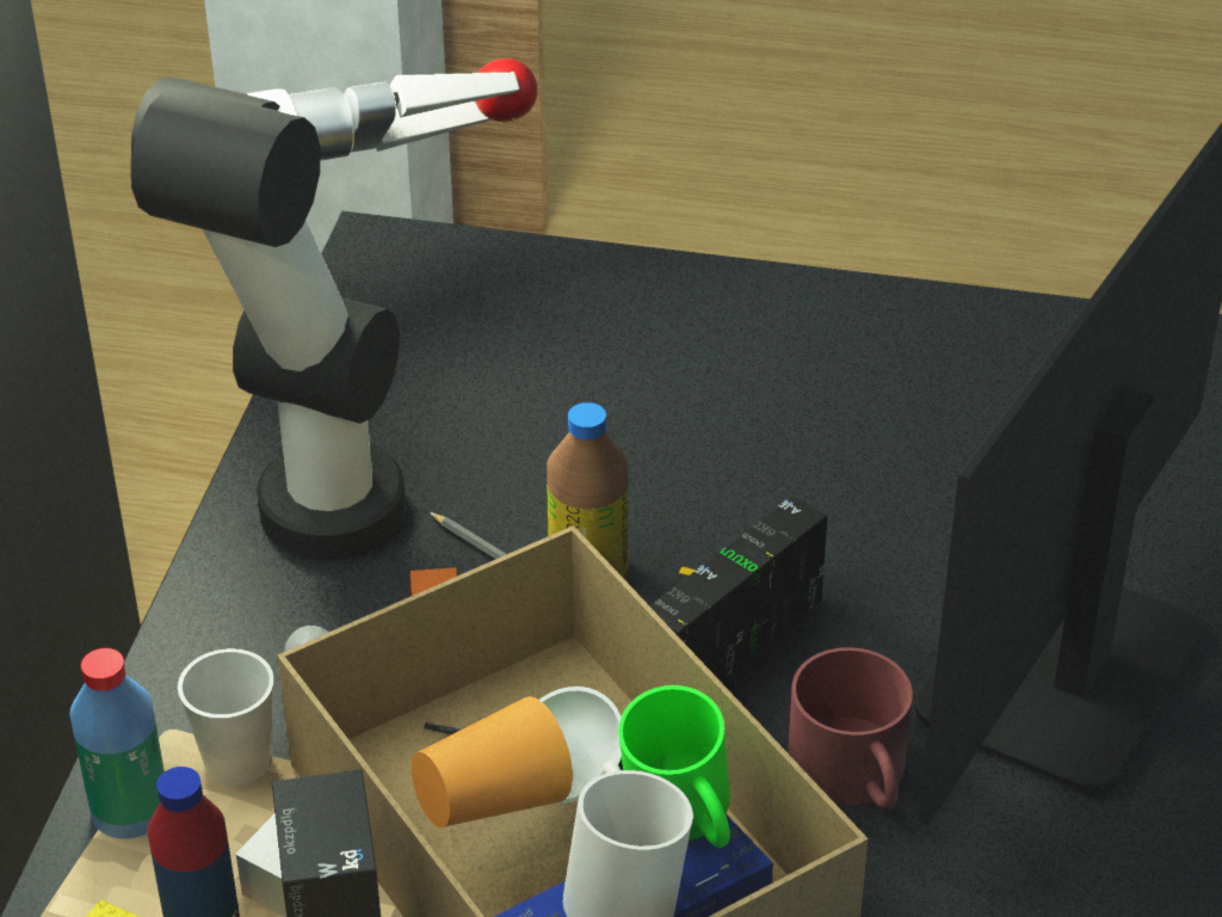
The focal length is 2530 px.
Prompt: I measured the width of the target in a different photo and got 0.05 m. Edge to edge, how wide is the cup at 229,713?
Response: It's about 0.06 m across.

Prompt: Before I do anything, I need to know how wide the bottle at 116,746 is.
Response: I'd estimate 0.06 m.

